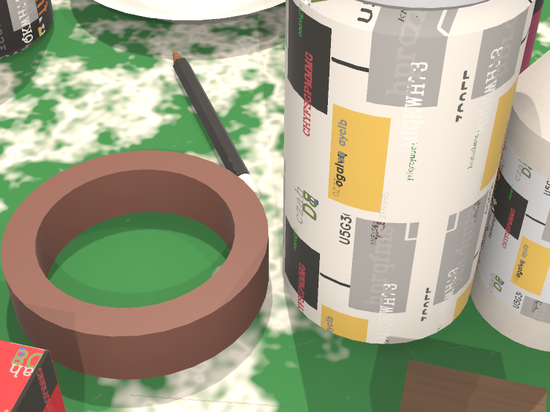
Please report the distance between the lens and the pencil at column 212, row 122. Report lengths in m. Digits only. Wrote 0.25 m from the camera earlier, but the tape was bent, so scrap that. 0.412
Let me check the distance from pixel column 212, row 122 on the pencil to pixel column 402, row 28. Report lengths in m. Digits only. 0.191
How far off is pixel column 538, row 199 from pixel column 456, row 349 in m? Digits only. 0.07
